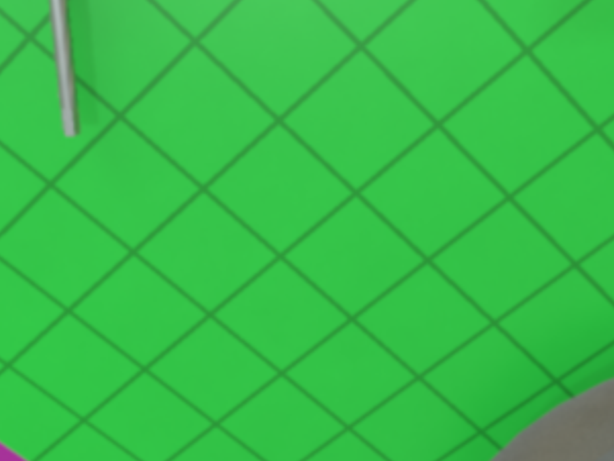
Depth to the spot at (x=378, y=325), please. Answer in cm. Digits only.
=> 37
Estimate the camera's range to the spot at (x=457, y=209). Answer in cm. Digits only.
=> 34.3
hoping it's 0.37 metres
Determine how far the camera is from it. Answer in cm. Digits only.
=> 34.3
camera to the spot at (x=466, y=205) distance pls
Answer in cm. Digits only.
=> 34.2
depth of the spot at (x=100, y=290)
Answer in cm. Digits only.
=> 36.8
